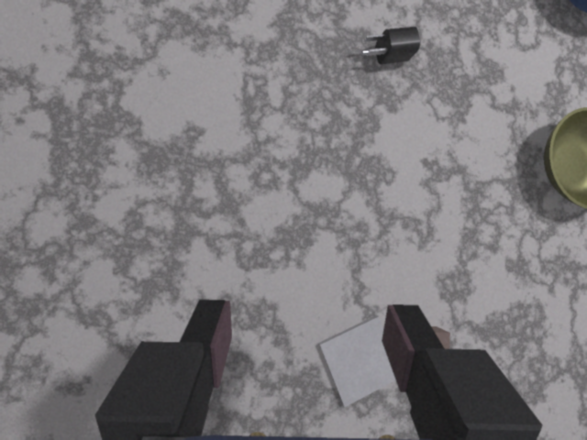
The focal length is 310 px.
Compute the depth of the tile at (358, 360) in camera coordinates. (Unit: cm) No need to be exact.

27 cm.

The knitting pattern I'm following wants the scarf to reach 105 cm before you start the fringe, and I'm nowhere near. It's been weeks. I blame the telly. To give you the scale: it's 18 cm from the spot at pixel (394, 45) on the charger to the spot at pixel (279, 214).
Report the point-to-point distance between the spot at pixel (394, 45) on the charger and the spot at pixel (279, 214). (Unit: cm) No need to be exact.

18 cm.

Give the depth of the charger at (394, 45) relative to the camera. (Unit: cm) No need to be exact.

27 cm.

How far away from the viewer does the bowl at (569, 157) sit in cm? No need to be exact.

32 cm.

